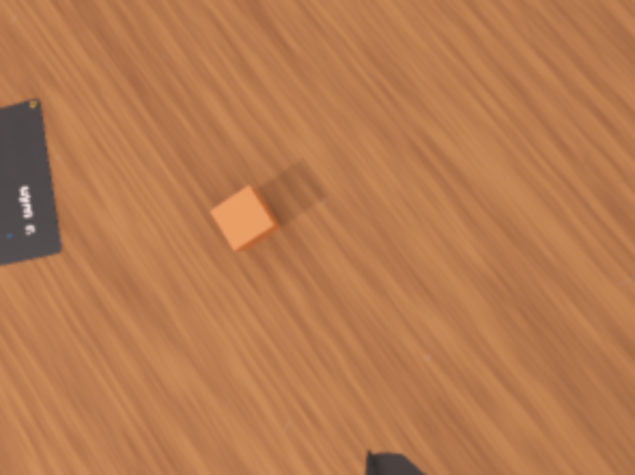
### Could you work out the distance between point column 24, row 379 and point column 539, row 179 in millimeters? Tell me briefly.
That's roughly 270 millimeters.

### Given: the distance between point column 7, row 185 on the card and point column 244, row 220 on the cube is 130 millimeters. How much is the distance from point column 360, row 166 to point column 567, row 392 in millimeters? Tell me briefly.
It comes to 123 millimeters.

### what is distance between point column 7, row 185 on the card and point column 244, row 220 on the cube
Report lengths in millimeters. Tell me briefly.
Straight line: 130 millimeters.

